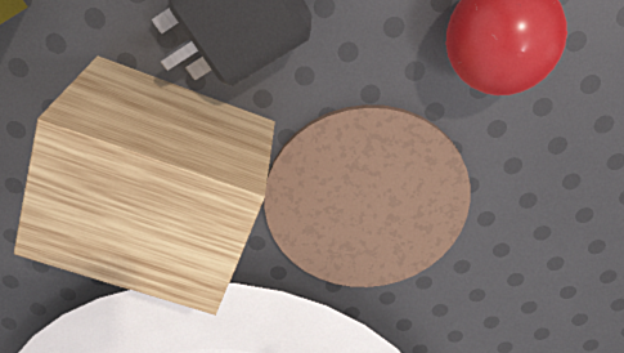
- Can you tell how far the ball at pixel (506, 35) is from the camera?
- 22.2 centimetres
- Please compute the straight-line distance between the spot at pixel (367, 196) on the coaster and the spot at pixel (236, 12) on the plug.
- 10.8 centimetres
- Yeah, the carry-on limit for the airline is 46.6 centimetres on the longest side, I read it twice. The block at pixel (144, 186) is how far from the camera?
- 21.9 centimetres
